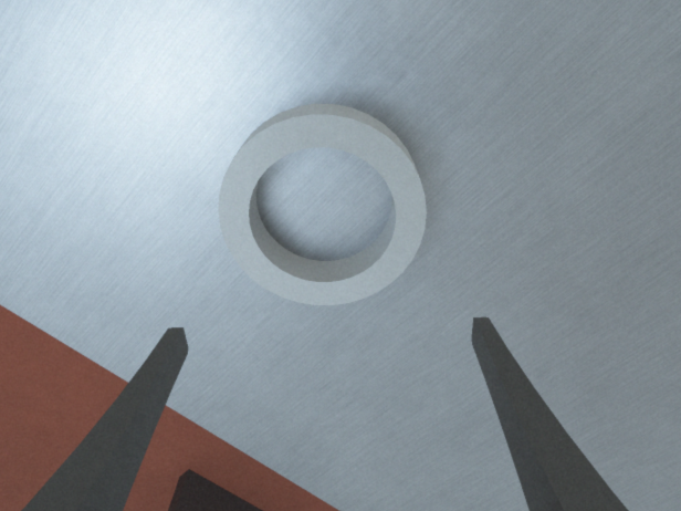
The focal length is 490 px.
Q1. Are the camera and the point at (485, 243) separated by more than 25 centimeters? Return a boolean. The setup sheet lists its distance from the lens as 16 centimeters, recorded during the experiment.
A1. False

